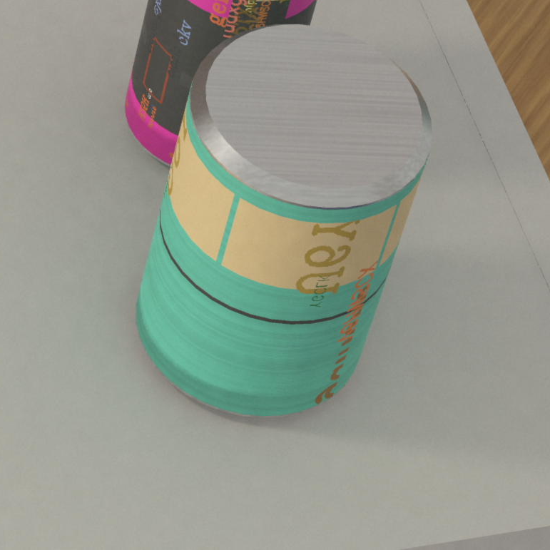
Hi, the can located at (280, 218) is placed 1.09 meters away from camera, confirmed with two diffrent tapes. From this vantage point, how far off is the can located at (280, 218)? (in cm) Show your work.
Distance from the camera = 109.0 cm, as given
No estimate is needed, so the answer is 109.0 cm.
